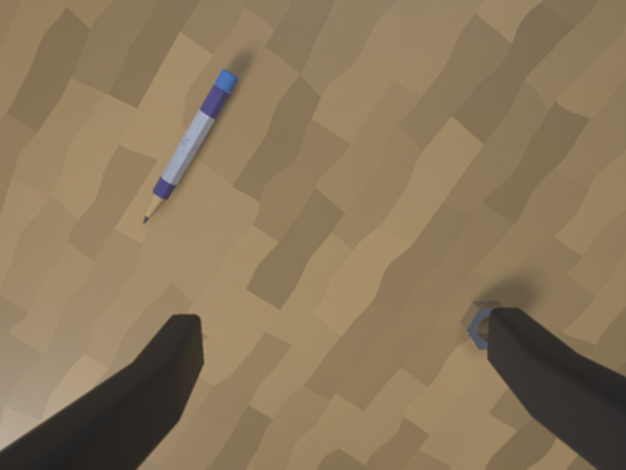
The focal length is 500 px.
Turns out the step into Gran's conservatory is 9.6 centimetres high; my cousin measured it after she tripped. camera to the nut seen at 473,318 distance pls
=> 29.9 centimetres
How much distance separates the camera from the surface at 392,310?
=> 31.3 centimetres
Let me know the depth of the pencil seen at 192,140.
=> 28.3 centimetres
